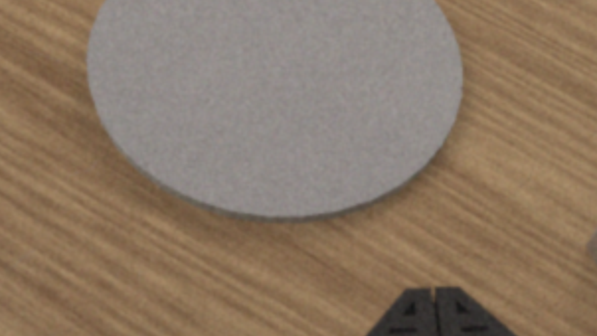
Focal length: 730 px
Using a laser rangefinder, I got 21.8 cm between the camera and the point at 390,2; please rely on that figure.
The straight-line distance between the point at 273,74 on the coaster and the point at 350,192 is 4.1 cm.
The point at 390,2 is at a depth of 21.8 cm.
